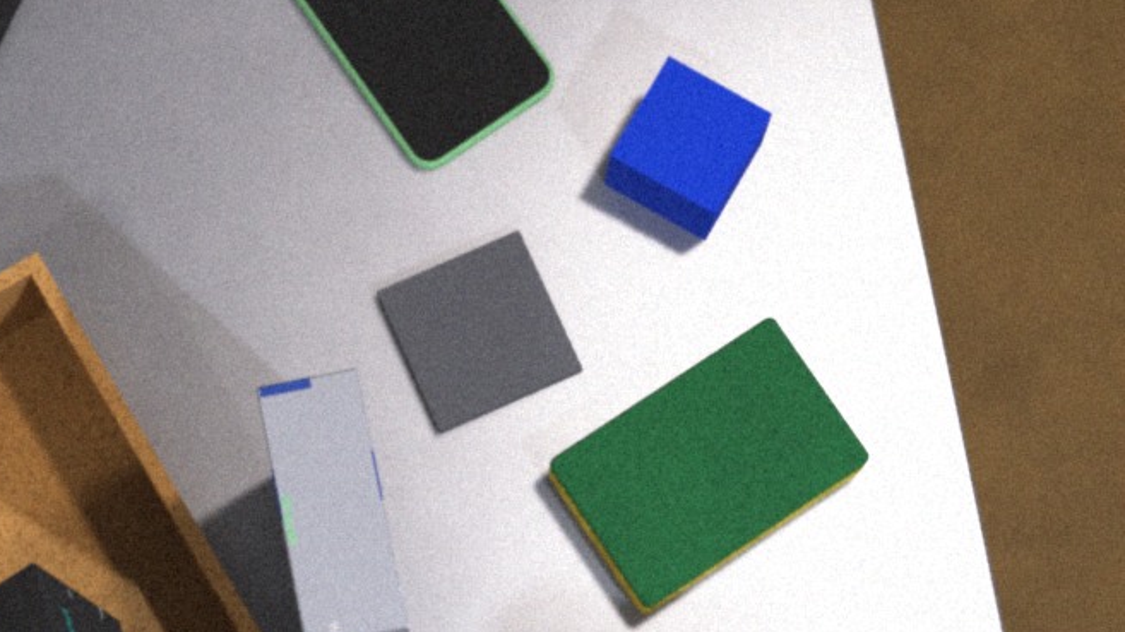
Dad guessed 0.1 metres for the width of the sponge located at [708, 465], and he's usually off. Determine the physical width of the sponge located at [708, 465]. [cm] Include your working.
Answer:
Distance ≈ 144.8 cm
Edges: (657, 387), (758, 538)
Apparent size = sqrt((758 - 657)^2 + (538 - 387)^2) = 182 px
Focal length ≈ 3520 px
True size = distance * apparent size / focal length = 144.8 * 182 / 3520 = 7.5 cm
